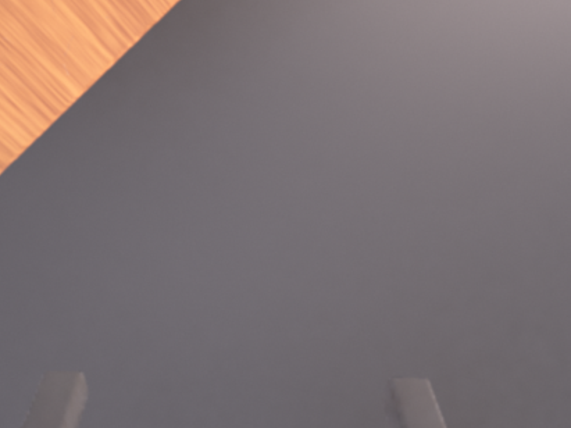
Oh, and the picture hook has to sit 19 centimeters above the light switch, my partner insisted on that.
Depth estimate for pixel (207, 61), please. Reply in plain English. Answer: Roughly 88.4 centimeters from the viewpoint.
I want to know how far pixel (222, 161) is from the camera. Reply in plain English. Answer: 98.7 centimeters, roughly.
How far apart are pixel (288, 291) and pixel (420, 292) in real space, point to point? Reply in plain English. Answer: The distance is about 30.4 centimeters.
